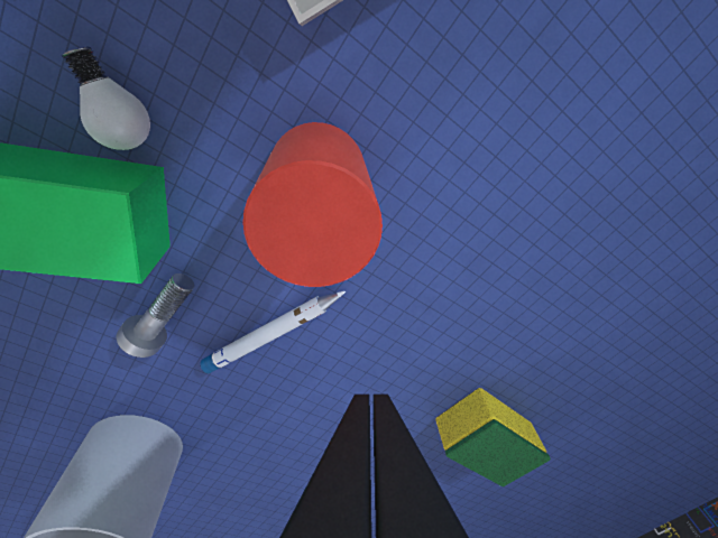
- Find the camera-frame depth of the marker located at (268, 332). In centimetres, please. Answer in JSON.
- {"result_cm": 27.7}
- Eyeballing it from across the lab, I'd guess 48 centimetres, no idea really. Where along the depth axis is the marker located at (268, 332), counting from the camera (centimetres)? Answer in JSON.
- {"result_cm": 27.7}
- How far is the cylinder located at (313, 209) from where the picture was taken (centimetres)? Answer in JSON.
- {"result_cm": 15.2}
